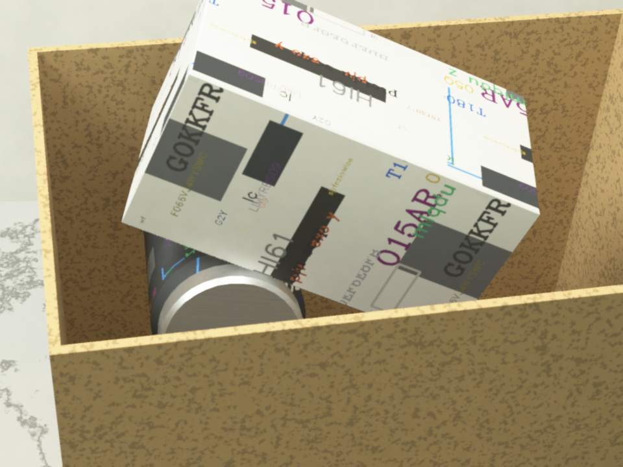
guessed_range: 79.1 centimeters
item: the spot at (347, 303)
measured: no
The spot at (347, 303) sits 54.7 centimeters from the camera.
